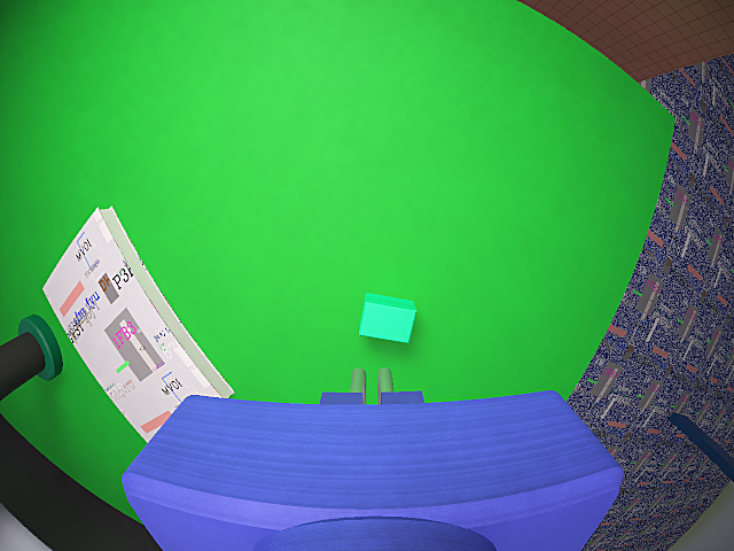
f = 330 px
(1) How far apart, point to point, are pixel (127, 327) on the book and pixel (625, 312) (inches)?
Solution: Looks like 51.3 inches.
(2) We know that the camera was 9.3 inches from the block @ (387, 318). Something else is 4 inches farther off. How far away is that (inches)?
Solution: Going by the figure you gave, it's 13.3 inches.
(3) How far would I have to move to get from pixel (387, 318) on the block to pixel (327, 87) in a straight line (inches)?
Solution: Straight line: 7.1 inches.
